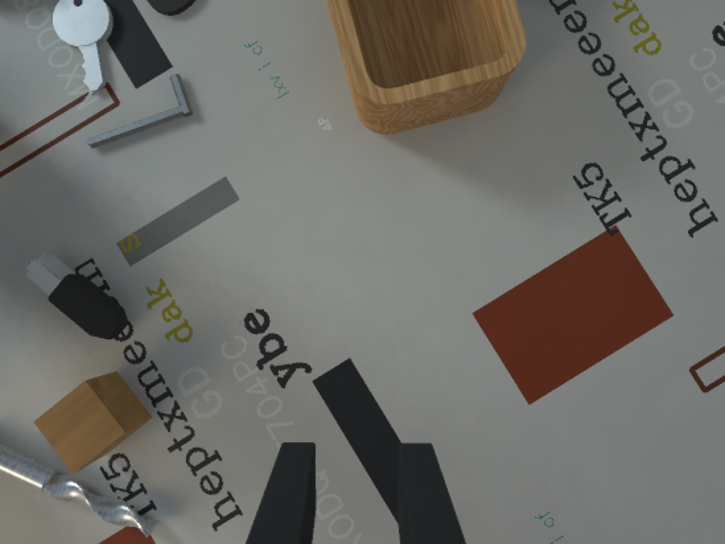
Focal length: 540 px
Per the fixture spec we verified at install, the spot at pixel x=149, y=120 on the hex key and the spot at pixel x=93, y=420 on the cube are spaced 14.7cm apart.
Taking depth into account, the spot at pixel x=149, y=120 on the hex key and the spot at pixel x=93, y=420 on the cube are 14.7cm apart.
